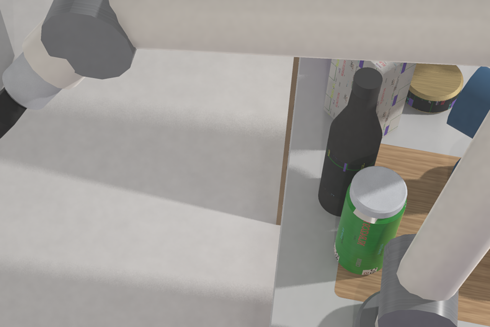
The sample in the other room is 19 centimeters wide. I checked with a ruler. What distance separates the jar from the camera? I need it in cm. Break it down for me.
Real size ≈ 6.4 cm
Endpoints: (341, 213), (398, 227)
Size in the image = √((398 − 341)² + (227 − 213)²) = 59 px
Focal length ≈ 800 px
Depth = focal length × real size ÷ size in the image = 800 × 6.4 ÷ 59 = 86.8 cm
